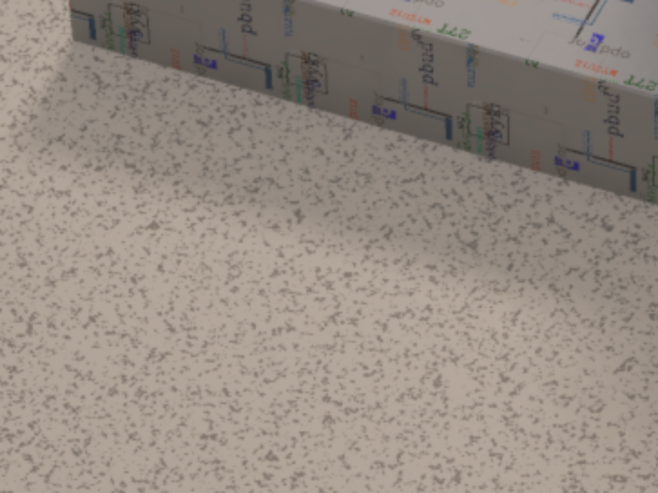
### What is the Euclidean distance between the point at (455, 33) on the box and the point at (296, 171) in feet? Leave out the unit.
0.2

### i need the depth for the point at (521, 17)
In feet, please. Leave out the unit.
4.4

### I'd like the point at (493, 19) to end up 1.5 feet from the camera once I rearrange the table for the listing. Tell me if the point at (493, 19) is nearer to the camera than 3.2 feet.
No.

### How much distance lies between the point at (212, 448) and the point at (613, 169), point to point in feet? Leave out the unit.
0.4

